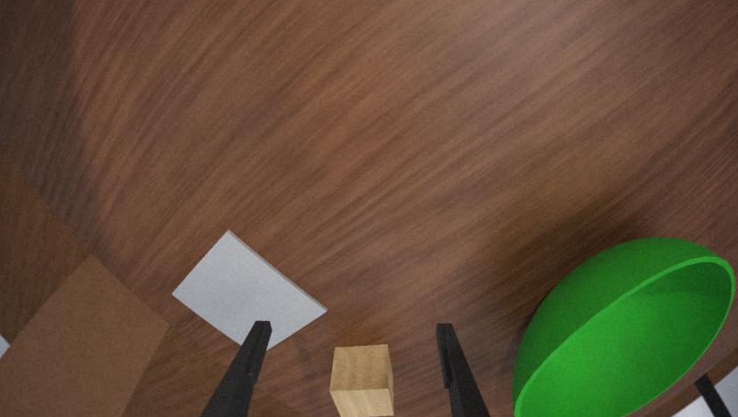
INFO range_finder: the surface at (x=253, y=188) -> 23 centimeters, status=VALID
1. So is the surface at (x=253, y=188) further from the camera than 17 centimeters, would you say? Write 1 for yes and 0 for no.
1
